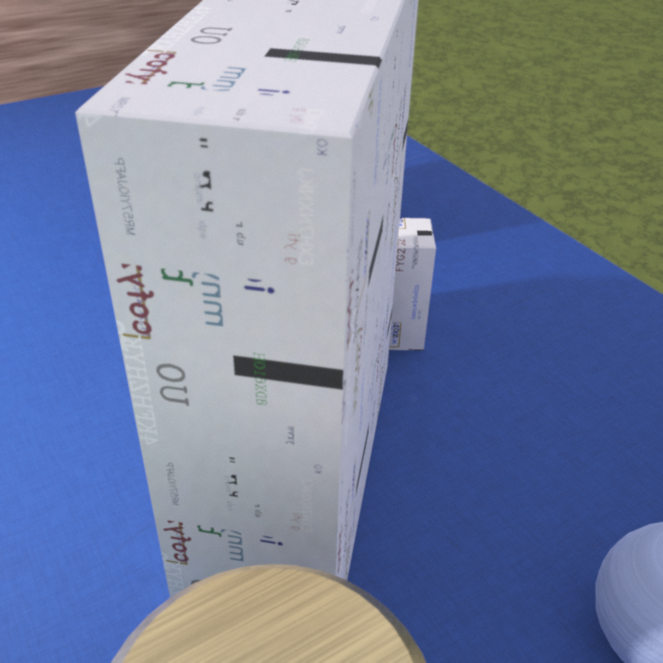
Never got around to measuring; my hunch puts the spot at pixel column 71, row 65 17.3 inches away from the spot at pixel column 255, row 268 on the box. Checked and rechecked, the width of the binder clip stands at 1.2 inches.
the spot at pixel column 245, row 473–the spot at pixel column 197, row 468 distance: 0.6 inches
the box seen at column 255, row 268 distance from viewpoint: 7.1 inches
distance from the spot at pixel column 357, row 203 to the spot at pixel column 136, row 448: 8.8 inches
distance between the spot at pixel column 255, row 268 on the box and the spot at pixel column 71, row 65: 24.1 inches
